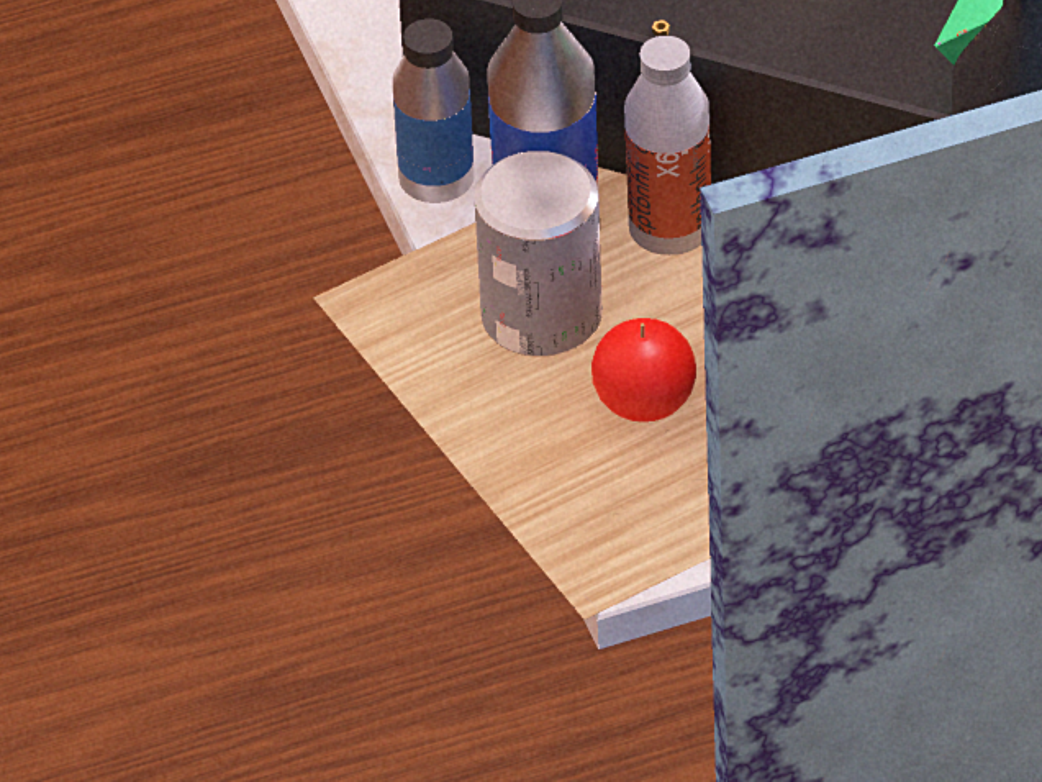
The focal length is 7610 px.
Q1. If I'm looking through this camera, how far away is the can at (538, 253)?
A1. 4.54 m.

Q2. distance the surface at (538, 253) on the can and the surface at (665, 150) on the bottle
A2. 0.12 m.

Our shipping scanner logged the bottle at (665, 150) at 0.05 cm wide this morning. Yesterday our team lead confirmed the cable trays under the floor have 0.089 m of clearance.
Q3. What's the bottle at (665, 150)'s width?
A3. About 0.05 m, going by the photo. Is 0.05 cm a typo?

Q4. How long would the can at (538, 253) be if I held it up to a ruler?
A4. 0.13 m.

